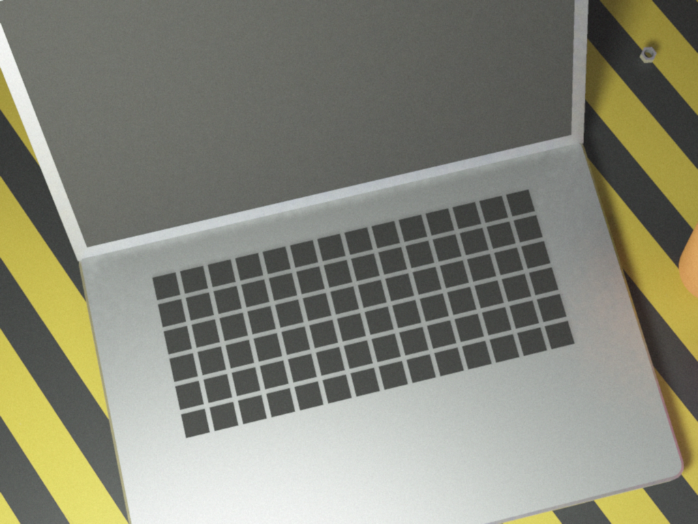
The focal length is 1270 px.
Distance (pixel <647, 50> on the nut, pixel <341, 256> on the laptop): 269 mm
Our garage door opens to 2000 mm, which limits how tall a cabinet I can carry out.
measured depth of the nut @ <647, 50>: 908 mm
